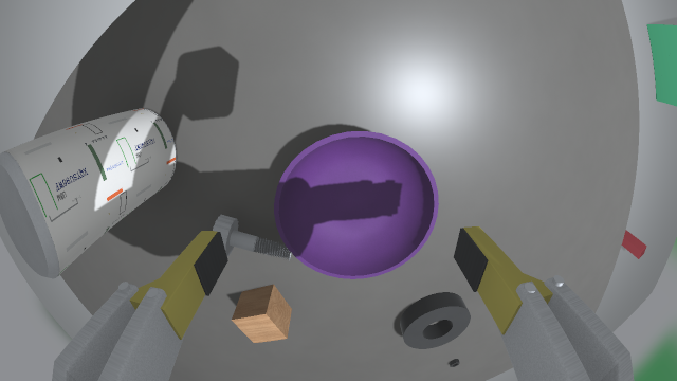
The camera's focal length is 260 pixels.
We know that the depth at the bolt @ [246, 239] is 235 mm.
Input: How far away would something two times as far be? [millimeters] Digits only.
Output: 470
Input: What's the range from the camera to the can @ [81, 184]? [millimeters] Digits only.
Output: 104
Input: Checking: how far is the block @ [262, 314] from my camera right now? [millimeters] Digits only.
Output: 245
